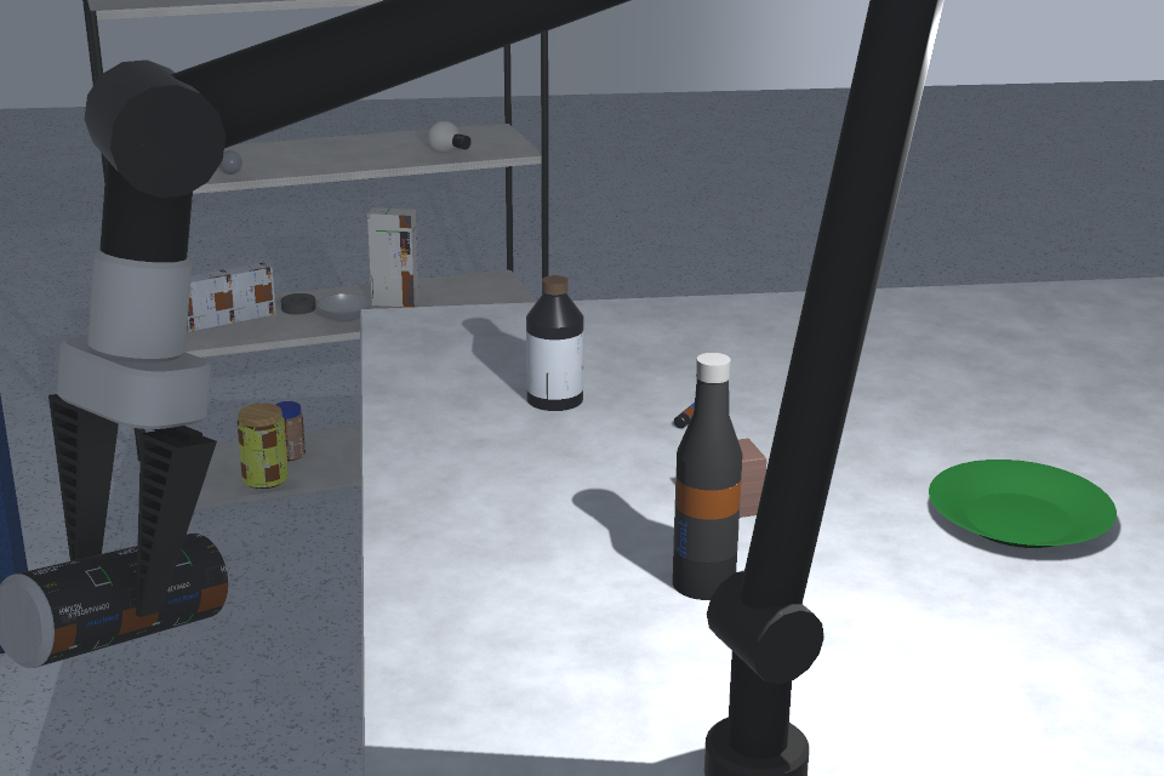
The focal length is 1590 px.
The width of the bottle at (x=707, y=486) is 59 mm.
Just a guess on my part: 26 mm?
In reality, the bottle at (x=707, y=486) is 59 mm wide.
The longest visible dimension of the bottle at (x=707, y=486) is 237 mm.
